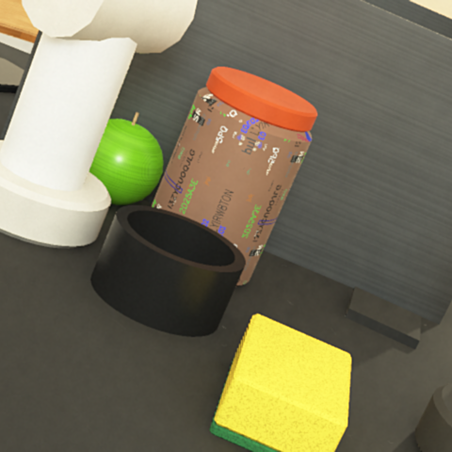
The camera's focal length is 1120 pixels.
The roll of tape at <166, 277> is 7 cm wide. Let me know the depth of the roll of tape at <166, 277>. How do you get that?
Physical size = 7.0 cm (as stated)
Endpoints: (102, 246), (230, 297)
Size in the image = sqrt((230 - 102)^2 + (297 - 246)^2) = 138 px
Distance = focal length * physical size / size in the image = 1120 * 7.0 / 138 = 56.8 cm
